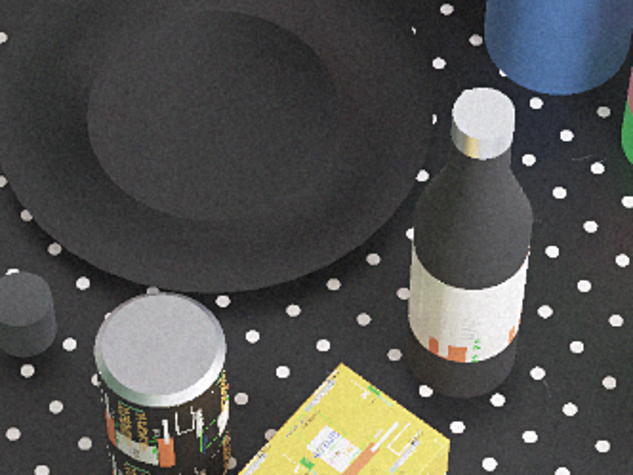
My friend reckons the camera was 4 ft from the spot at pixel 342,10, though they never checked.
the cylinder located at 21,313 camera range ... 5 ft
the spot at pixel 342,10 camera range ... 6 ft
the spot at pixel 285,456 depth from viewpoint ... 5 ft
